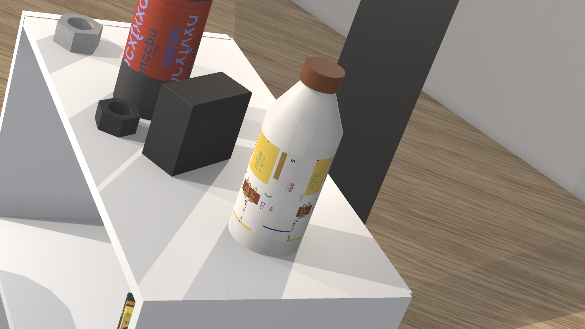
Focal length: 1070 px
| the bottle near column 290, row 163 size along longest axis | 0.154 m |
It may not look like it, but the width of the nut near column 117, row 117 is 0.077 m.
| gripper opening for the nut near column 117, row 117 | 0.077 m |
